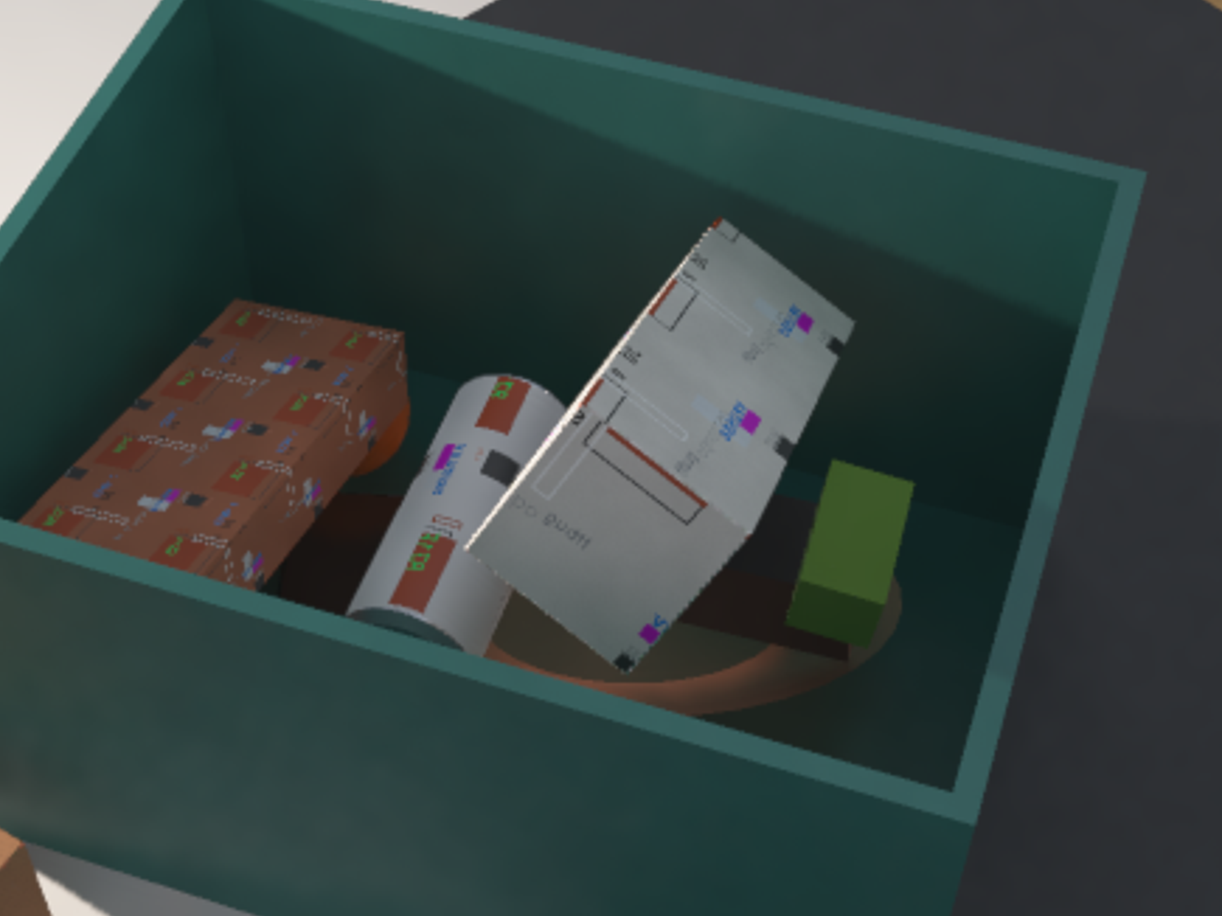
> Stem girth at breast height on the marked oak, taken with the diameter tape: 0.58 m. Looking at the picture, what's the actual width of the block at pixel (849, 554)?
0.031 m.
